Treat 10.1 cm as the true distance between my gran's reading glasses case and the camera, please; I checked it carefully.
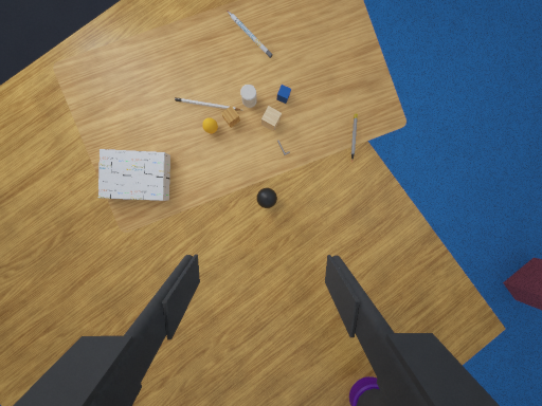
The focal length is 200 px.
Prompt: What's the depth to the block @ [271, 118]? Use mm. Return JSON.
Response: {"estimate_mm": 398}

